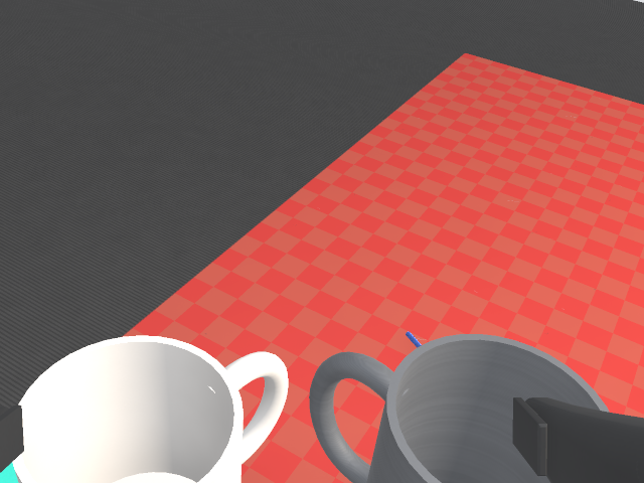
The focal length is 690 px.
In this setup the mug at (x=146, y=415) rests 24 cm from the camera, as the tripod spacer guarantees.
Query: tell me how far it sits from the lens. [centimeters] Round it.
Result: 24 cm from the camera.
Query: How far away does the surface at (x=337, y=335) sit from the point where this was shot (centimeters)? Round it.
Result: The depth is 33 cm.
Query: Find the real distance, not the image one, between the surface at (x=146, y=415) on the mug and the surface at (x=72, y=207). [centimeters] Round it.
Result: I get 162 cm.
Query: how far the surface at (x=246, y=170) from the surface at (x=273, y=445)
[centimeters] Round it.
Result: 171 cm
